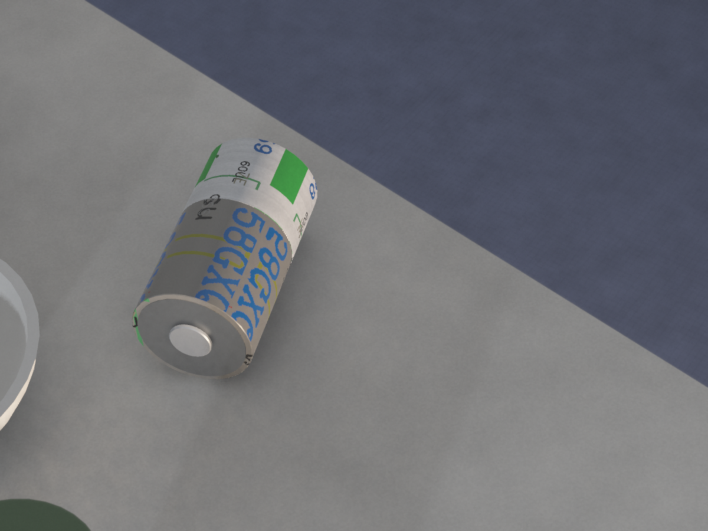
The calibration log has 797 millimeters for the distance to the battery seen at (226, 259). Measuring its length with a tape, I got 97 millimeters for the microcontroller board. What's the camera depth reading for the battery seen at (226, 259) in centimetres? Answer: 79.7
